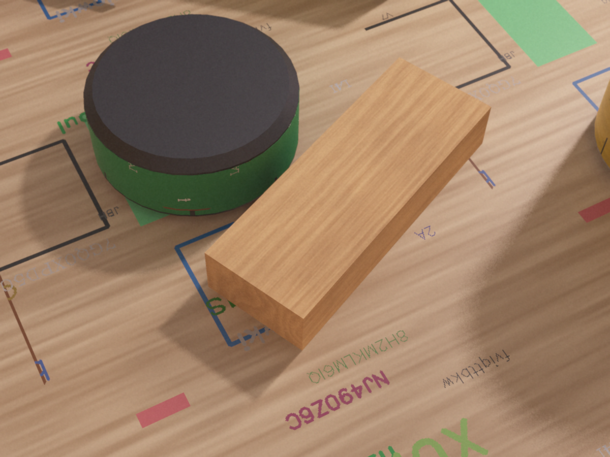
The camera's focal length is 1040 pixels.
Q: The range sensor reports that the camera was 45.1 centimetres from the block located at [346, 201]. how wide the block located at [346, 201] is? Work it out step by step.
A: Distance from the camera: about 45.1 cm (as stated)
Edge pixels: (302, 155), (399, 239)
Span in pixels = sqrt((399 - 302)^2 + (239 - 155)^2) = 128 px
Real span = distance from the camera * span in pixels / focal length = 45.1 * 128 / 1040 = 5.6 cm
